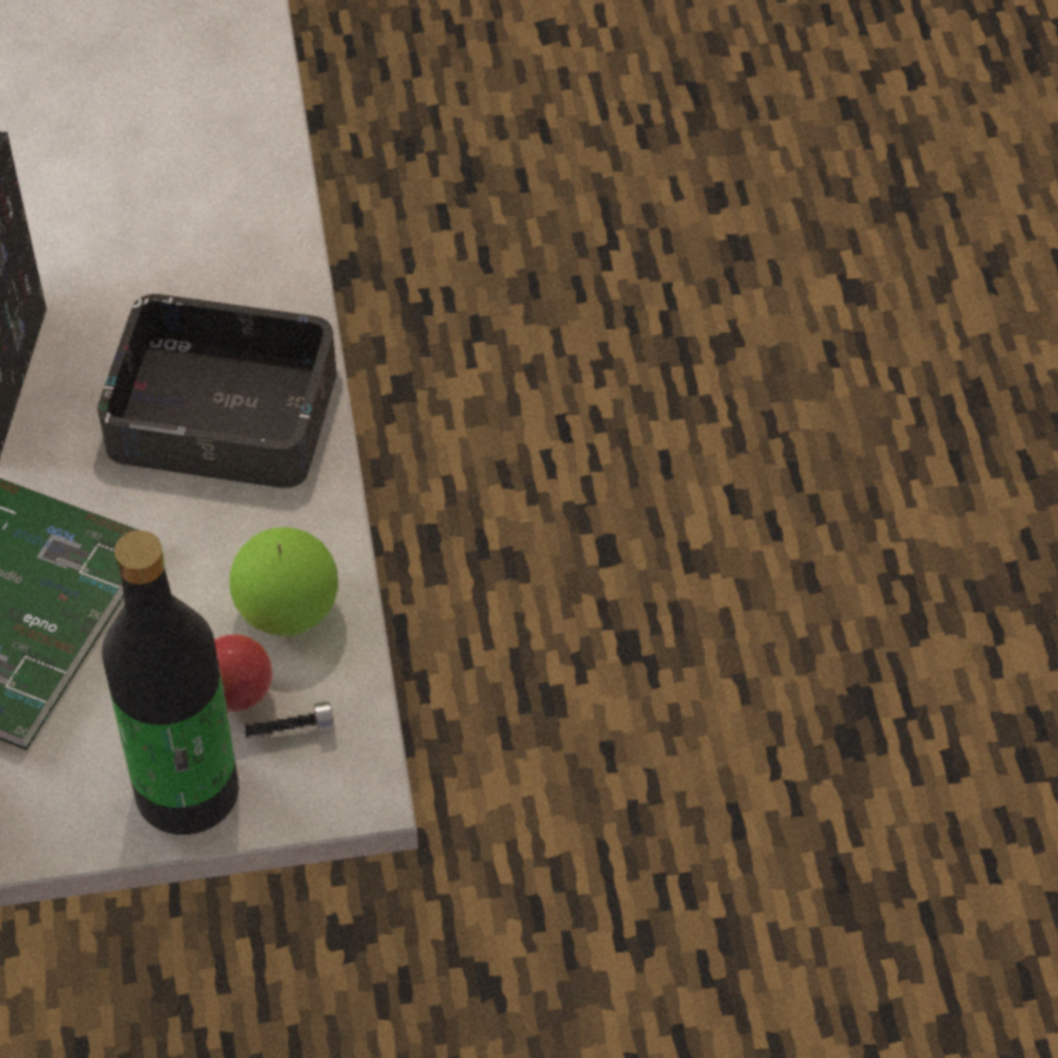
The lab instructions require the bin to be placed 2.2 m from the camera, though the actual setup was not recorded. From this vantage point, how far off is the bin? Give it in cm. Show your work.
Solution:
True size ≈ 17.3 cm
Edge pixels: (108, 373), (327, 406)
Size in the image = √((327 - 108)² + (406 - 373)²) = 221 px
Focal length ≈ 2790 px
Distance from the camera = focal length · true size / size in the image = 2790 · 17.3 / 221 = 218.4 cm
